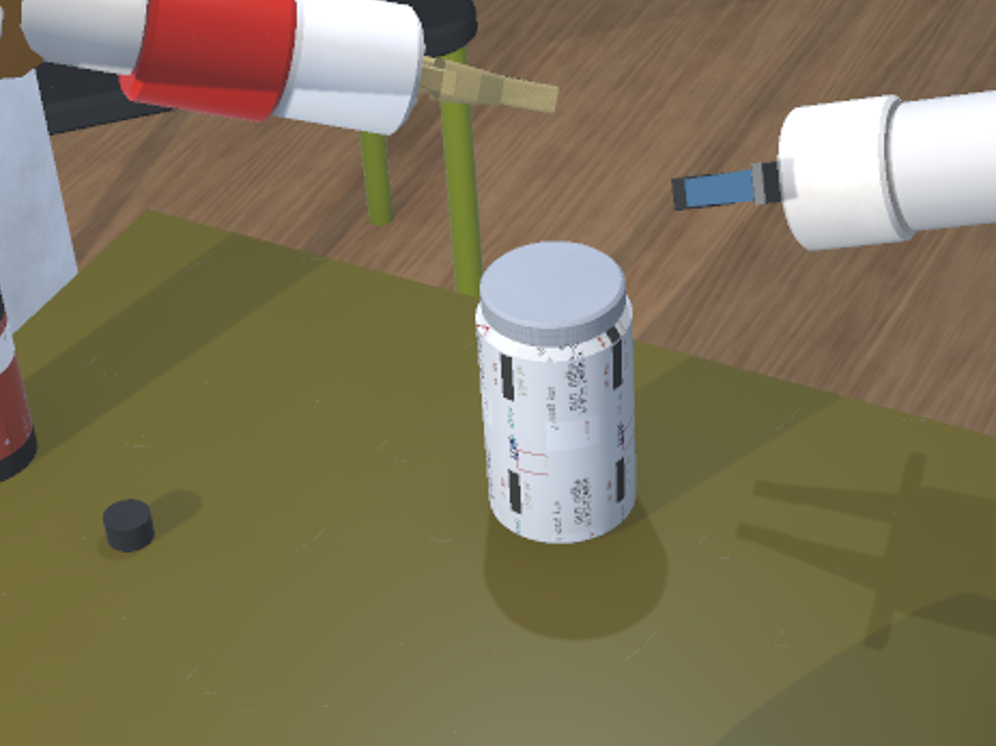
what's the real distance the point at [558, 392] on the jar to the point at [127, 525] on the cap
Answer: 0.248m or so.
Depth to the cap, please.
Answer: The cap sits about 1.224m away.
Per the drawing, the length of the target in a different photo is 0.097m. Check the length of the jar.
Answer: That's around 0.158m.
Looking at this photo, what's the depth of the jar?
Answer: Roughly 1.151m.
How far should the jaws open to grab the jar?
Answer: Probably around 0.076m.
